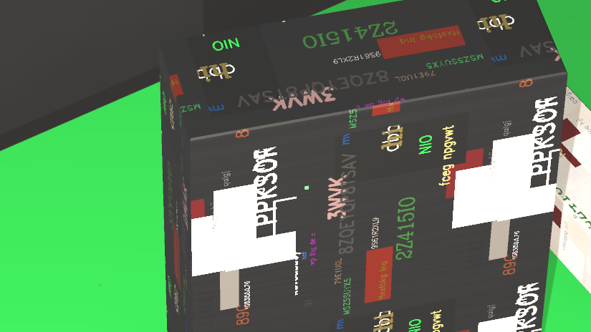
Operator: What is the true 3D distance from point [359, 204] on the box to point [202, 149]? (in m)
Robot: 0.09
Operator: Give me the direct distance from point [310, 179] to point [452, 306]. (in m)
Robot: 0.12
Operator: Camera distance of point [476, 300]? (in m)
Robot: 1.48
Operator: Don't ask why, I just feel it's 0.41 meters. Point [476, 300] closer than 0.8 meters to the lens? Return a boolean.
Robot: false
